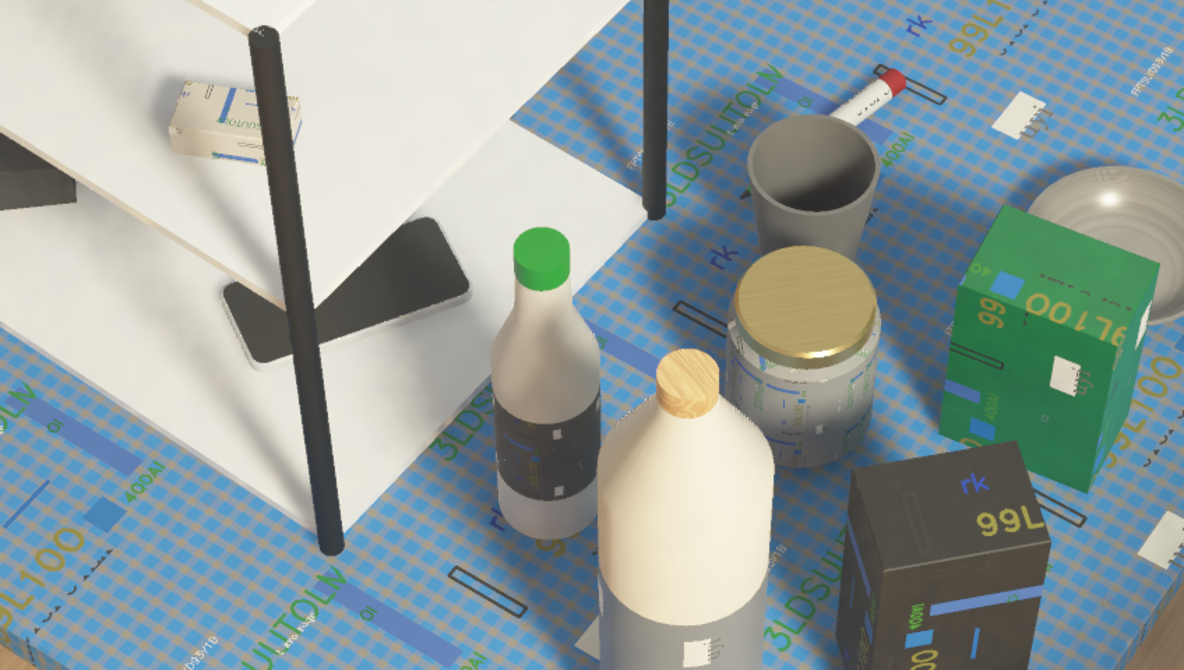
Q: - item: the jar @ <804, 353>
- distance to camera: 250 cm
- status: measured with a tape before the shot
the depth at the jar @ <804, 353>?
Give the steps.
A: Depth = 250.0 cm (your figure)
No estimate is needed, so the answer is 250.0 cm.
